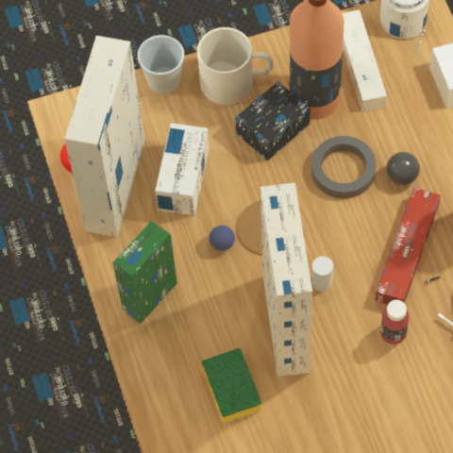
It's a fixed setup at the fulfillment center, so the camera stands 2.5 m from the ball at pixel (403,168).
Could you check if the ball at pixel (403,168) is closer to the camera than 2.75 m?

Yep.

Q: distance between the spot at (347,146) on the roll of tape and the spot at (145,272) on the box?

A straight line from the spot at (347,146) on the roll of tape to the spot at (145,272) on the box would be 0.4 m long.

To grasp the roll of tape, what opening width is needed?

The span of the roll of tape from edge to edge is 0.09 m.

